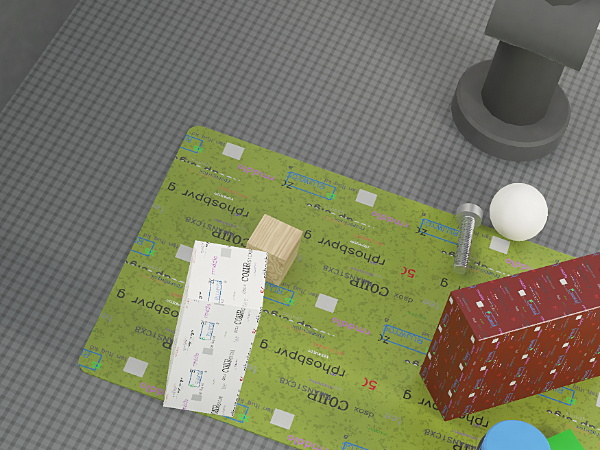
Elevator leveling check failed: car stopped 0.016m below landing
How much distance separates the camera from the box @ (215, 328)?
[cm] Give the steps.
Physical span ≈ 7.6 cm
Opposite edges: (178, 321), (253, 337)
Span in the image = sqrt((253 - 178)^2 + (337 - 321)^2) = 77 px
Focal length ≈ 1990 px
Depth = focal length * physical span / span in the image = 1990 * 7.6 / 77 = 196.4 cm
